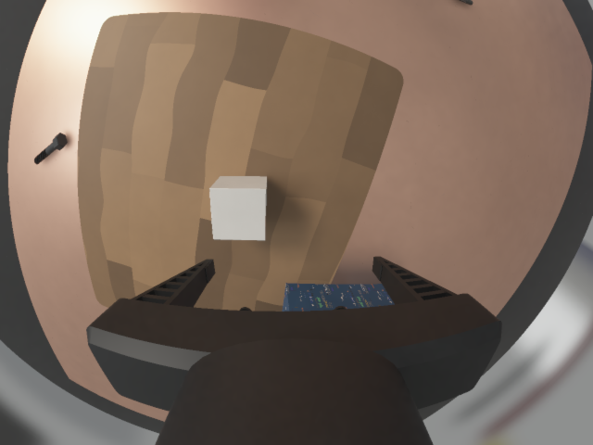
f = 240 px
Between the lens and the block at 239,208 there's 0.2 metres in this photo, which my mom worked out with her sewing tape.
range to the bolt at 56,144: 0.17 metres
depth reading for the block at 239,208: 0.2 metres
